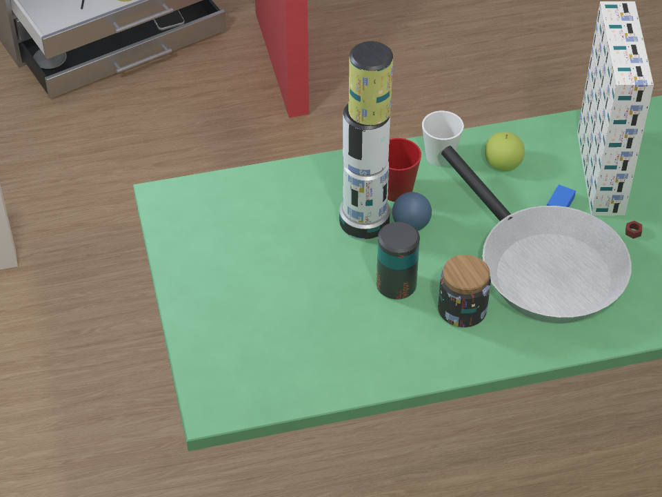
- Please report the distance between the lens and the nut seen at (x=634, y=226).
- 2.52 metres
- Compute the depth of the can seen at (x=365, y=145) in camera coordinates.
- 2.35 metres
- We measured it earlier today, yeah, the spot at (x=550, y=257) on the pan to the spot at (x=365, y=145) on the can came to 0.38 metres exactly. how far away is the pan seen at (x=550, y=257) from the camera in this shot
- 2.49 metres
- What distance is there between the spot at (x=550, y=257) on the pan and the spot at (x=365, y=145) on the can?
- 0.38 metres
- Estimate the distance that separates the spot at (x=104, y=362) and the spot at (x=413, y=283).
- 1.16 metres
